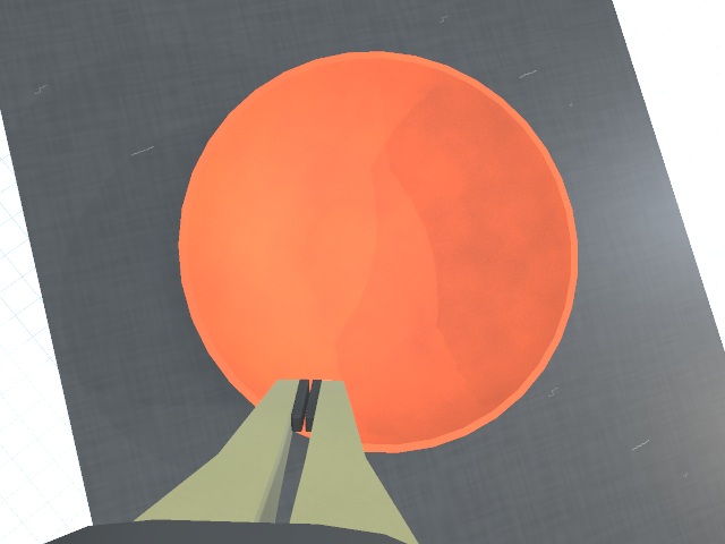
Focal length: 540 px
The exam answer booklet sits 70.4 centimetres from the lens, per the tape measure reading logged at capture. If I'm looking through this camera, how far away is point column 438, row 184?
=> about 26.4 centimetres
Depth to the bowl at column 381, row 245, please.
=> about 25.9 centimetres
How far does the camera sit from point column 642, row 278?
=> about 28.3 centimetres
